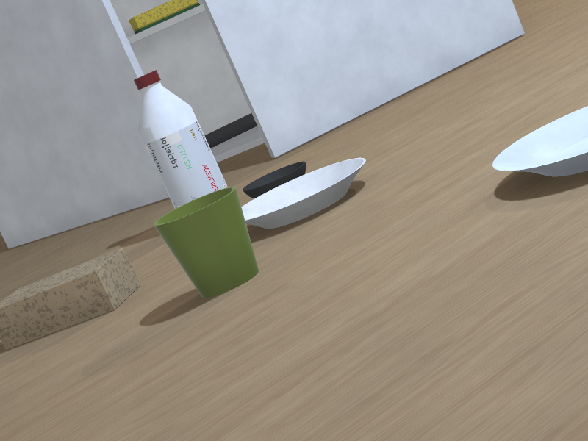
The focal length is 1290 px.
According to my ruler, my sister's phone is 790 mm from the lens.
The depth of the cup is 1093 mm.
